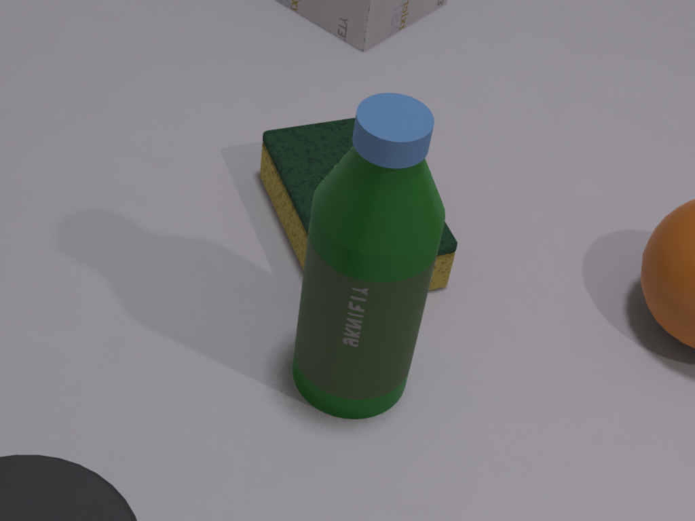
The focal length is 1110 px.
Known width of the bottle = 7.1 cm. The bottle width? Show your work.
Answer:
True size ≈ 7.1 cm (from the question)
So the width is 7.1 cm.
